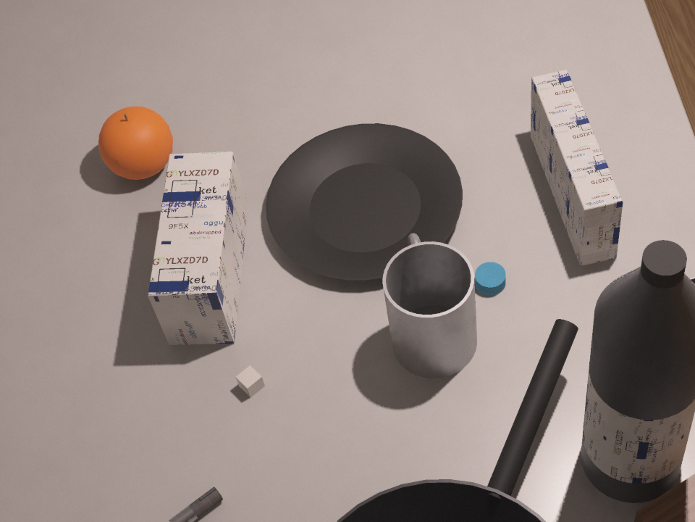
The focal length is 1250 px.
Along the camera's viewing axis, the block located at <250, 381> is 1.182 m out.
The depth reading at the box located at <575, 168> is 1.19 m.
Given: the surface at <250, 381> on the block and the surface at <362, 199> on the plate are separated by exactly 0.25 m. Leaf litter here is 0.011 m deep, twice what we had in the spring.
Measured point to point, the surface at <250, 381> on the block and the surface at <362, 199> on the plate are 0.25 m apart.
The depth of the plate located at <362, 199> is 1.332 m.
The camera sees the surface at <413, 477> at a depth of 1.145 m.
